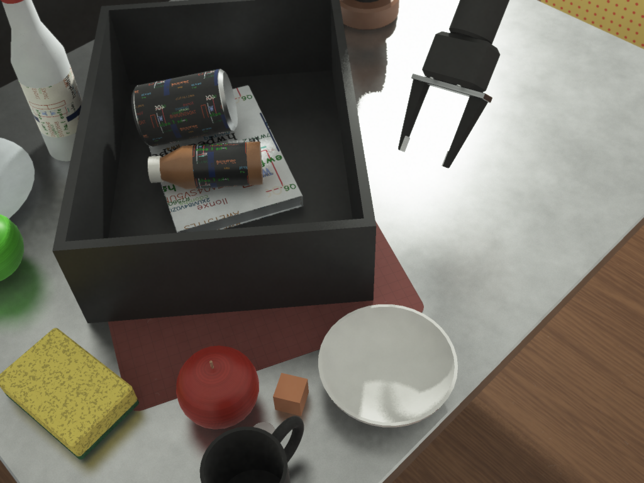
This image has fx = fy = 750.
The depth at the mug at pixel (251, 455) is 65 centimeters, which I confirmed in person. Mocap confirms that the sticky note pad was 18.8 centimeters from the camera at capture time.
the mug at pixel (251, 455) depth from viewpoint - 65 centimeters.
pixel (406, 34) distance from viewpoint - 109.6 centimeters.
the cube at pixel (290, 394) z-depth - 69.7 centimeters.
